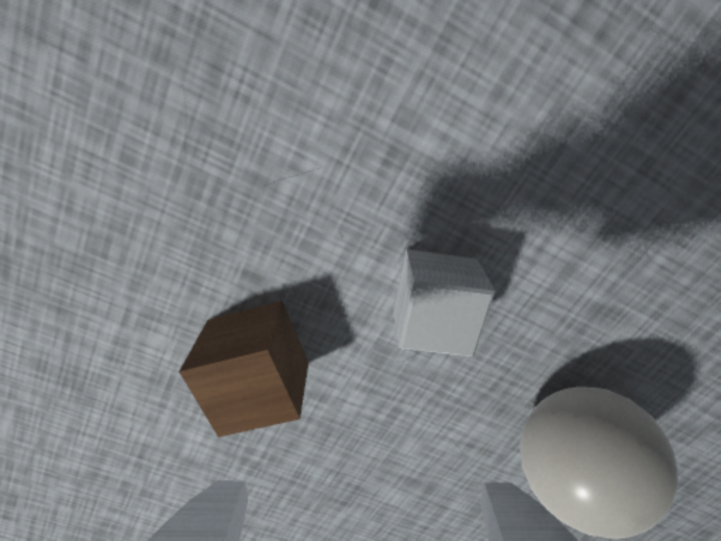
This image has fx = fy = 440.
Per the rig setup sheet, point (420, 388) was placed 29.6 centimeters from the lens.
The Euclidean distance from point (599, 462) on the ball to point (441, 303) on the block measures 12 centimeters.
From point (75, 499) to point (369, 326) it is 28 centimeters.
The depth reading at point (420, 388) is 29.6 centimeters.
